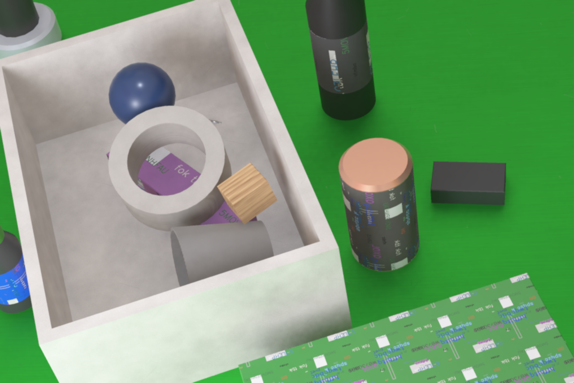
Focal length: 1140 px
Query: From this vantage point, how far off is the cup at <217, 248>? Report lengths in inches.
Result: 40.4 inches.
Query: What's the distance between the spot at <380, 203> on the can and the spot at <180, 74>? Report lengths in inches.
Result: 13.8 inches.
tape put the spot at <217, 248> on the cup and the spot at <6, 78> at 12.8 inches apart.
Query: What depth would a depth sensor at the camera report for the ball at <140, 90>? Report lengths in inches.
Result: 43.5 inches.
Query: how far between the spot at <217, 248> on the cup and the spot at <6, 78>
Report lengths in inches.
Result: 12.8 inches.
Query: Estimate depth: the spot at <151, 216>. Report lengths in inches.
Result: 42.1 inches.
